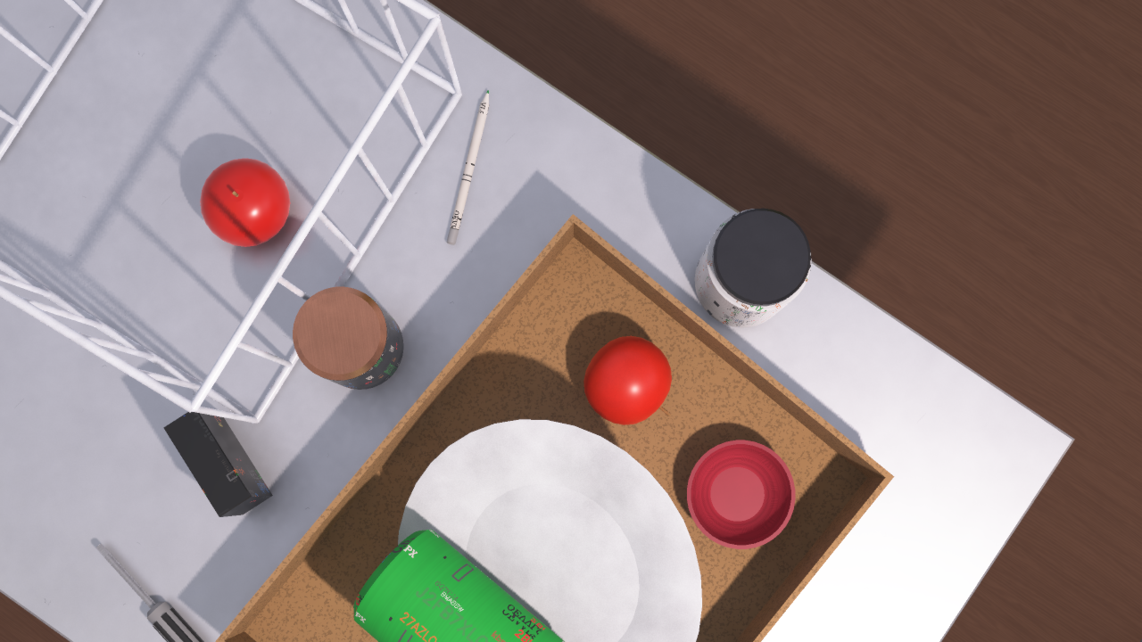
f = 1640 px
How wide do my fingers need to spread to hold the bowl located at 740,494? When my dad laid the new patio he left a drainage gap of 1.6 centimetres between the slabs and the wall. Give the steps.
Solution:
Depth ≈ 122.7 cm
Opposite edges: (687, 494), (794, 494)
Apparent size = 794 - 687 = 107 px
Real size = depth × apparent size / focal length = 122.7 × 107 / 1640 = 8.0 cm
